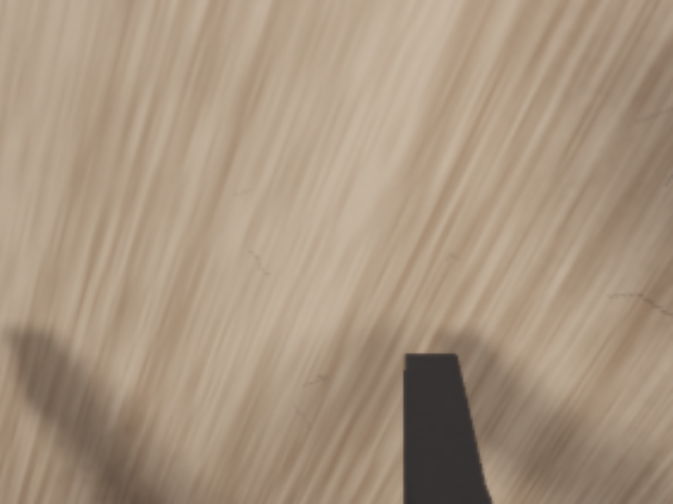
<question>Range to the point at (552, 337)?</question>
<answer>In camera coordinates, the point at (552, 337) has a depth of 15.1 cm.</answer>
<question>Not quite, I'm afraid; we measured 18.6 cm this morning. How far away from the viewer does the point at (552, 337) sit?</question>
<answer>The z-distance from the camera to the point at (552, 337) is 18.6 cm.</answer>
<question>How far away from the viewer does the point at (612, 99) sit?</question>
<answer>Along the camera's viewing axis, the point at (612, 99) is 15.5 cm out.</answer>
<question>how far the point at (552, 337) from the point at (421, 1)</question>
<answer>A string stretched from the point at (552, 337) to the point at (421, 1) would measure 7.9 cm.</answer>
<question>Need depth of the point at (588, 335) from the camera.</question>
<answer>The point at (588, 335) is at a depth of 18.5 cm.</answer>
